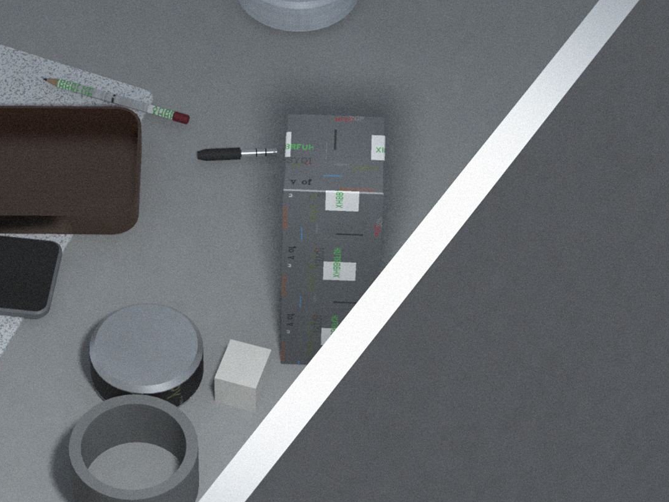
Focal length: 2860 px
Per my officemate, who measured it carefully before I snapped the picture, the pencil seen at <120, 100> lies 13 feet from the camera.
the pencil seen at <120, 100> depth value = 13 feet
